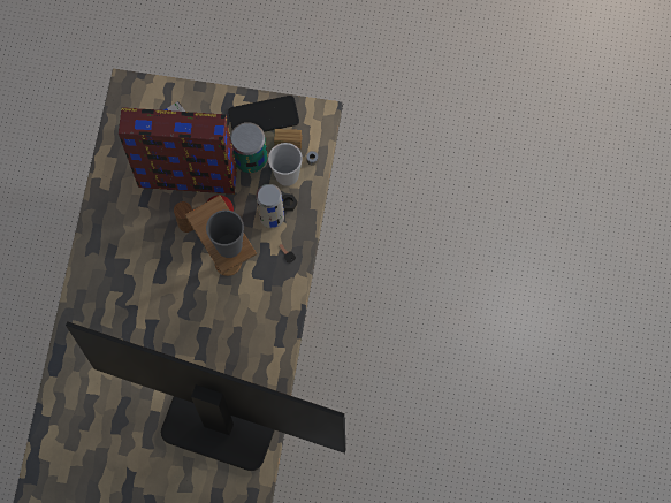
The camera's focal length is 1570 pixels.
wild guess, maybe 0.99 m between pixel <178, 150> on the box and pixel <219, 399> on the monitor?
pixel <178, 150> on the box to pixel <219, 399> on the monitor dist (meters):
0.53
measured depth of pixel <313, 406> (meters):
2.79
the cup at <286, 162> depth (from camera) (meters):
3.37
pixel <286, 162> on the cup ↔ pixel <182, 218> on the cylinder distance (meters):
0.27
